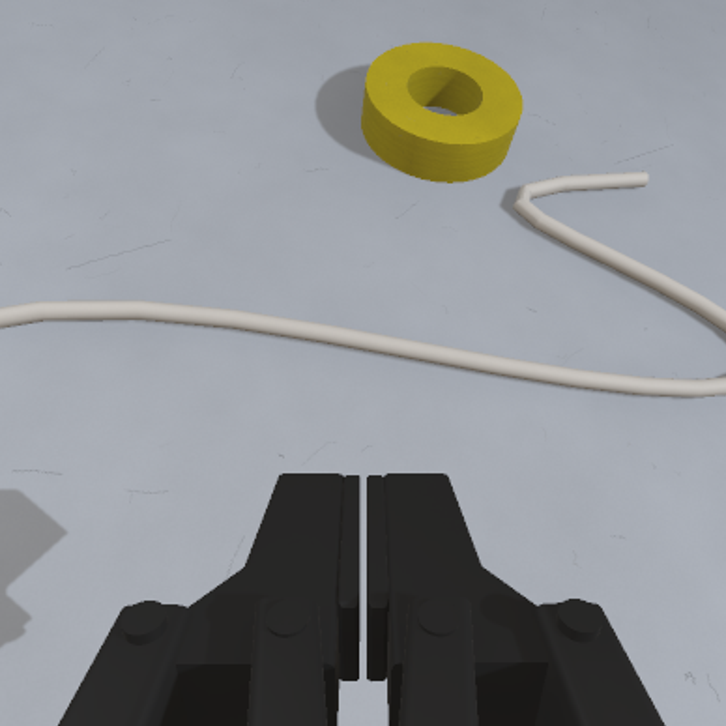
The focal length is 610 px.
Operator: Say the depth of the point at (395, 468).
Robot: Roughly 0.184 m.
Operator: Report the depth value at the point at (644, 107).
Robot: The depth is 0.297 m.
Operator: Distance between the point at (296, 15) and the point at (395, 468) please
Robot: Around 0.239 m.
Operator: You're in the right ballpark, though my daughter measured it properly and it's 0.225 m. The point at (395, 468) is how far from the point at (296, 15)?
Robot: Straight line: 0.225 m.
